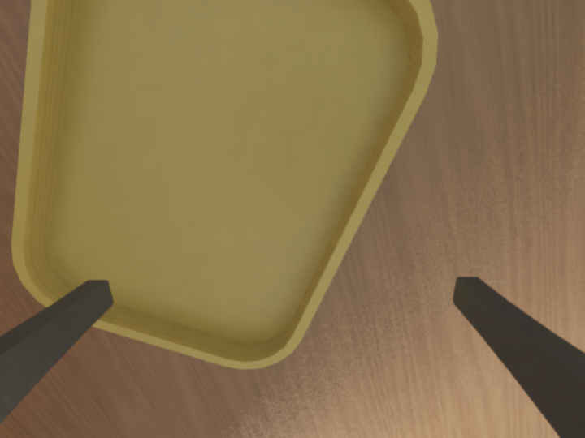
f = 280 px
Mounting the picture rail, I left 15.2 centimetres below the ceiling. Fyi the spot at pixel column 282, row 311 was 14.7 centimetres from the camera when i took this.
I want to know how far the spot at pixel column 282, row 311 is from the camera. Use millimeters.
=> 147 mm
